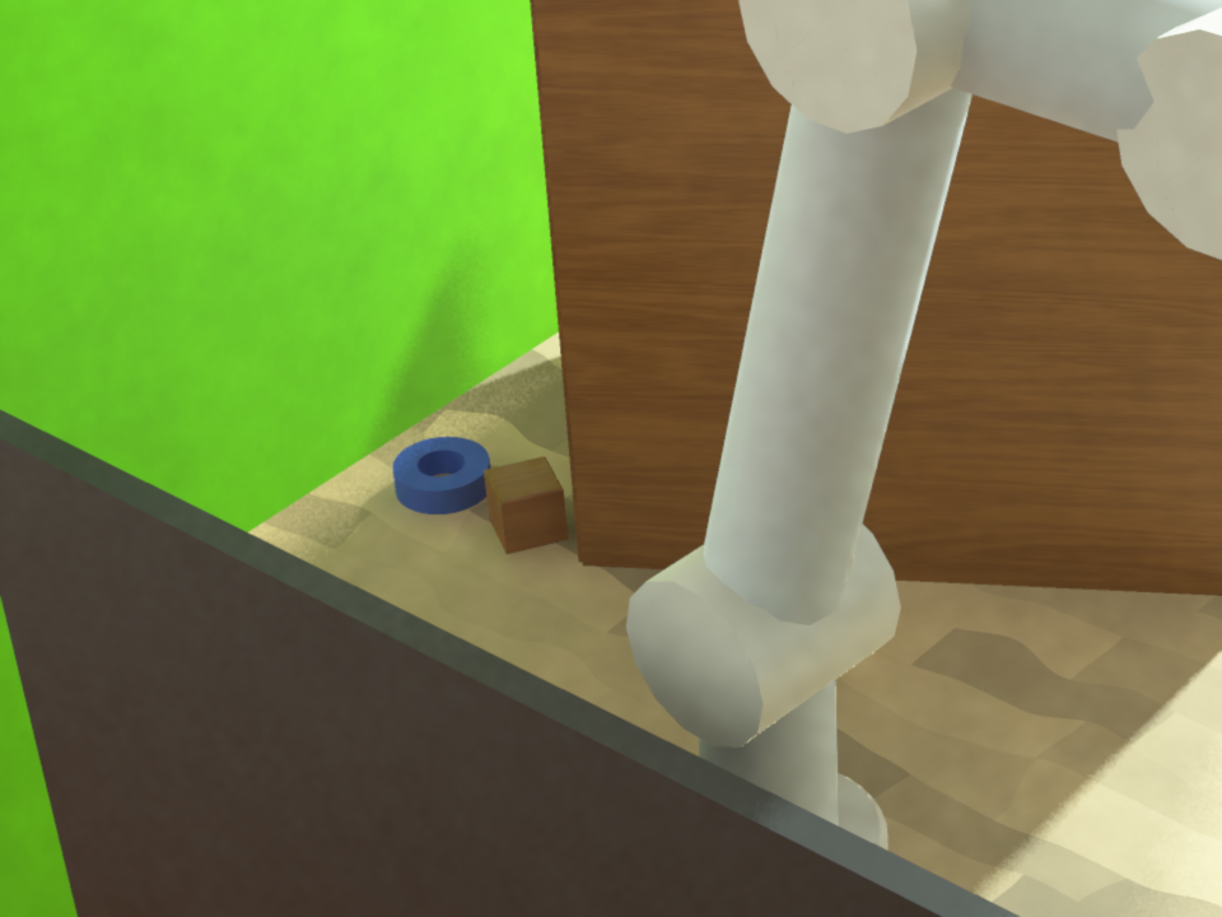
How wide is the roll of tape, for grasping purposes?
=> Approx. 0.06 meters
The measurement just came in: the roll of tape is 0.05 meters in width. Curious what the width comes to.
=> 0.05 meters
